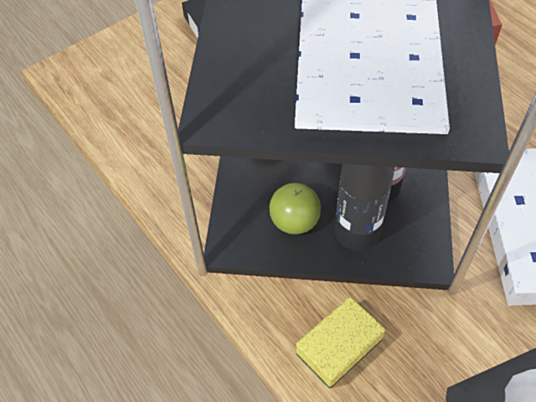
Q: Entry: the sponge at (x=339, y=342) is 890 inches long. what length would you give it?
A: Roughly 3.7 inches. The 890 inches figure must have the wrong number or unit.
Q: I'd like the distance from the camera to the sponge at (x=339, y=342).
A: 30.9 inches
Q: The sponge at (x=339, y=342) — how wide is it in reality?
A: 2.4 inches
